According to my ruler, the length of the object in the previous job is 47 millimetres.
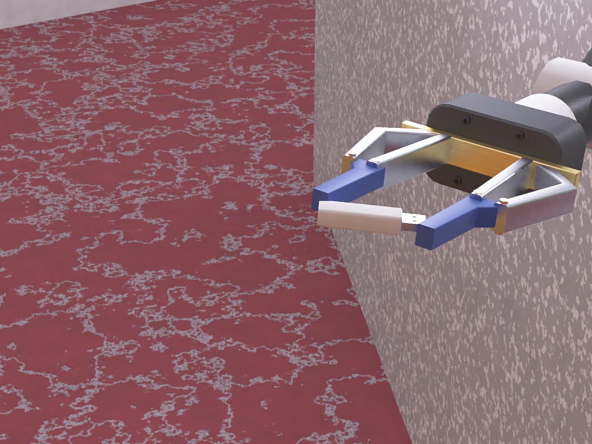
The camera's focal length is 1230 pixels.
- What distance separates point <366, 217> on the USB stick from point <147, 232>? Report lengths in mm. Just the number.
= 2067
